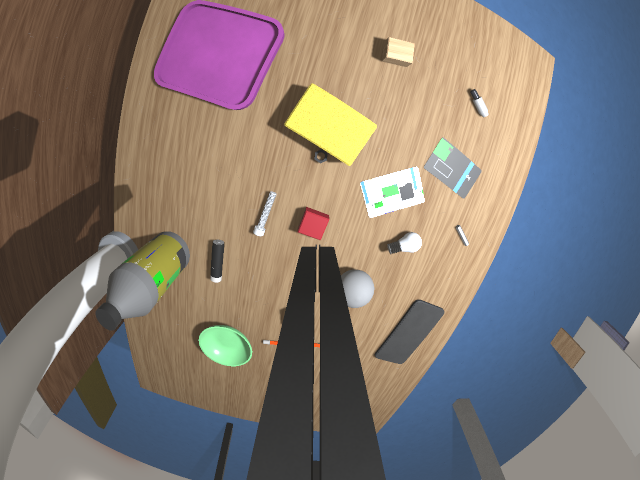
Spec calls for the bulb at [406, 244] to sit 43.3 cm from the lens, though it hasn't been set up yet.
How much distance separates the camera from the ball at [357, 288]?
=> About 36.7 cm
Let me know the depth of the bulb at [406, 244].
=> About 37.4 cm
